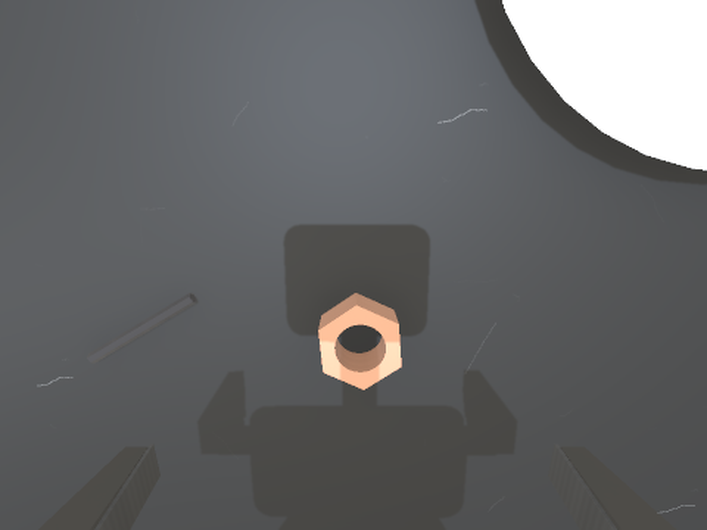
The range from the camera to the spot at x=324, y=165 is 15 cm.
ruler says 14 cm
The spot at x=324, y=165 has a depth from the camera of 14 cm.
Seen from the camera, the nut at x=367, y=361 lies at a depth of 14.9 cm.
